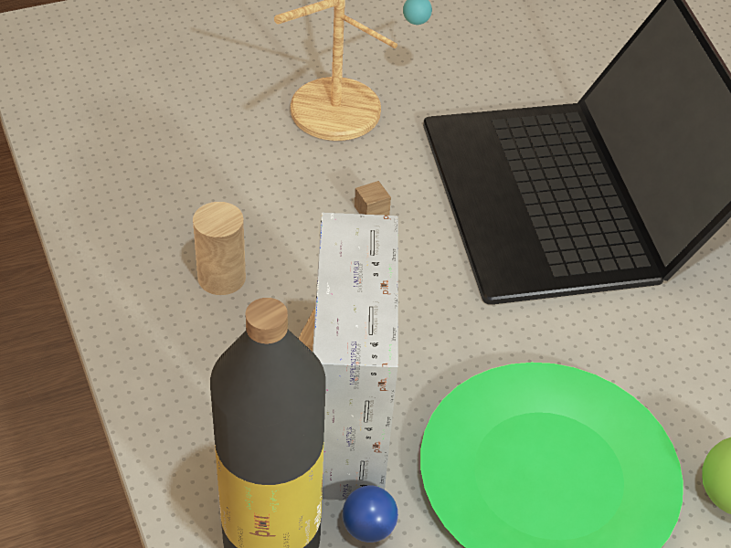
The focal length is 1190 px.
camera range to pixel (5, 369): 1950 mm
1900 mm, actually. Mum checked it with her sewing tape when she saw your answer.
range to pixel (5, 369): 1900 mm
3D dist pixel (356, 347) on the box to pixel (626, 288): 431 mm
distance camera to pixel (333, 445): 1017 mm
